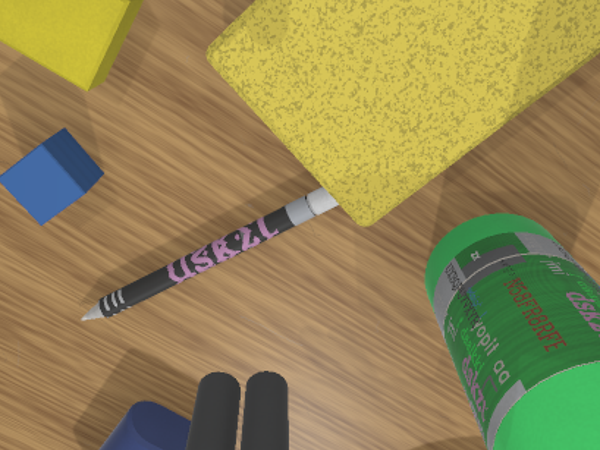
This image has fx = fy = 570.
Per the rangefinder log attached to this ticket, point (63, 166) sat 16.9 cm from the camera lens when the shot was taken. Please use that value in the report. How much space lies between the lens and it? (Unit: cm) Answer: The z-distance from the camera to point (63, 166) is 16.9 cm.
